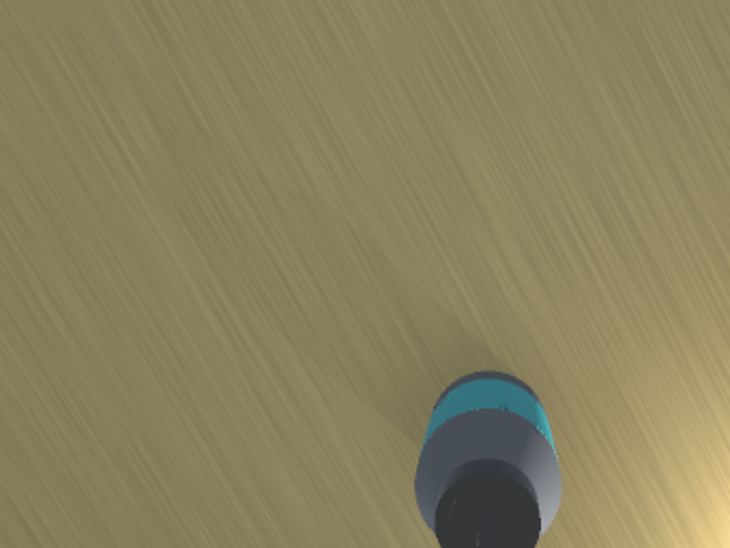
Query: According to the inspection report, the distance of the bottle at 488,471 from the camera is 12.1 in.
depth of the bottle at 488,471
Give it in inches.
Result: 12.1
